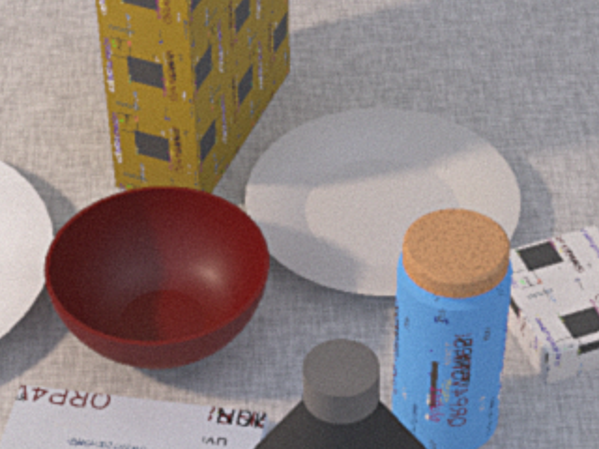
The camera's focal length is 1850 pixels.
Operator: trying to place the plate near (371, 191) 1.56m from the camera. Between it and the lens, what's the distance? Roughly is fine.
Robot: 1.23m
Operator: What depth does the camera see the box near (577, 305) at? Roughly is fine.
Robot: 1.13m
